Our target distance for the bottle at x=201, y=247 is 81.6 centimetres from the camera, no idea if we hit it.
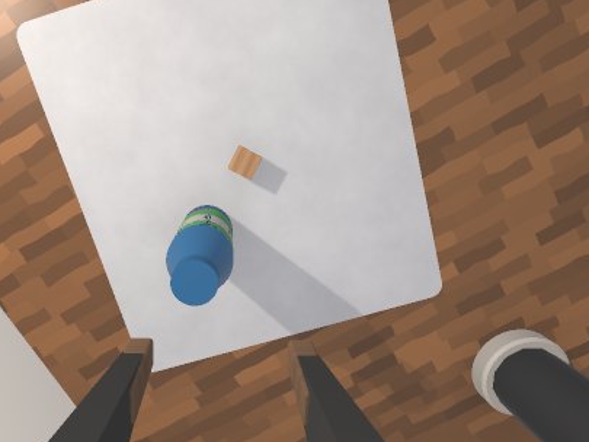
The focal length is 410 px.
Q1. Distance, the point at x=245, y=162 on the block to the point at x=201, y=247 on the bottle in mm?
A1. 118 mm.

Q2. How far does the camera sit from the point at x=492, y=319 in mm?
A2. 455 mm.

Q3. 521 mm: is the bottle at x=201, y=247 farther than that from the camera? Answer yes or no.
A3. No.

